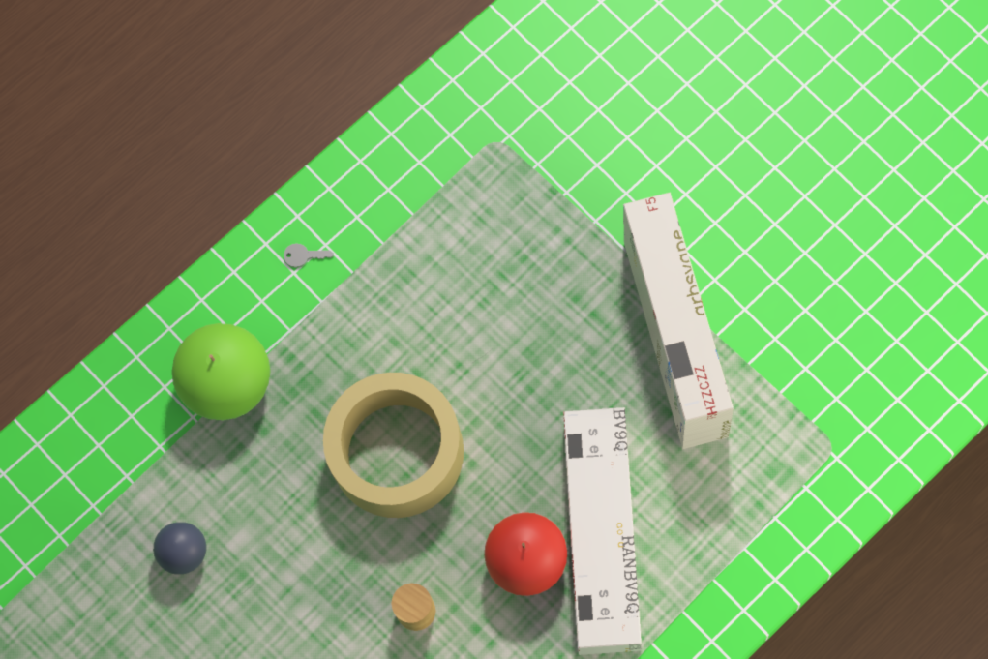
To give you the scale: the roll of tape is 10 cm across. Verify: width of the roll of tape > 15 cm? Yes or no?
no
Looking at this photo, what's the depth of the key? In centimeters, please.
around 176 cm
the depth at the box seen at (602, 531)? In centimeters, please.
around 166 cm
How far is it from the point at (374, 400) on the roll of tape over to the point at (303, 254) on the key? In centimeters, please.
around 14 cm
